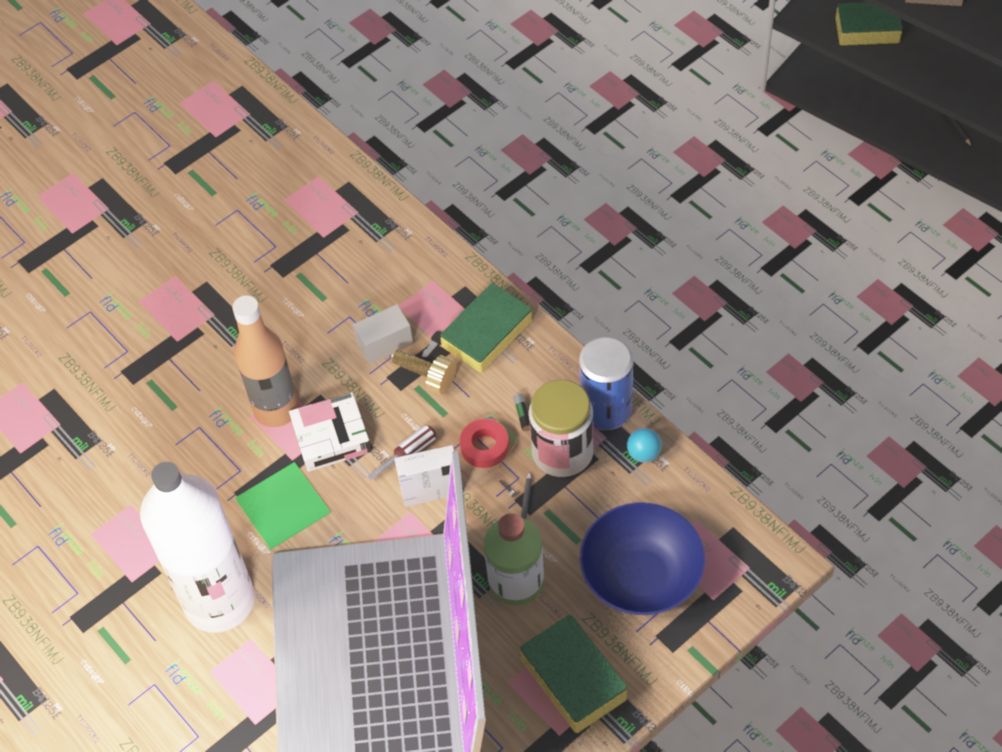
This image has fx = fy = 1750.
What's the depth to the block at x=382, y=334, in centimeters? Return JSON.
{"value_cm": 228}
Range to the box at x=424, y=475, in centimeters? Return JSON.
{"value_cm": 214}
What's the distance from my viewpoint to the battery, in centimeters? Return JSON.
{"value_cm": 224}
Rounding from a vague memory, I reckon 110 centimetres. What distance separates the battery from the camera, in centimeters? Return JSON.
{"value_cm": 224}
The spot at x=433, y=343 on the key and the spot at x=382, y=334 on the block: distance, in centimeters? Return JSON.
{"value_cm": 8}
